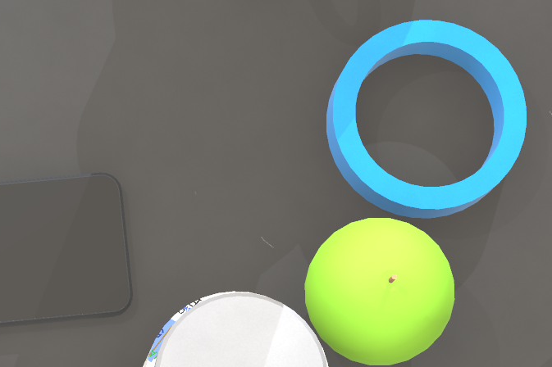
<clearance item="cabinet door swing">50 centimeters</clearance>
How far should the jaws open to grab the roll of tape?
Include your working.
Depth ≈ 114.9 cm
Opposite edges: (354, 189), (496, 47)
Span in pixels = √((496 − 354)² + (189 − 47)²) = 201 px
Focal length ≈ 2250 px
True span = depth × span in pixels / focal length = 114.9 × 201 / 2250 = 10.3 cm
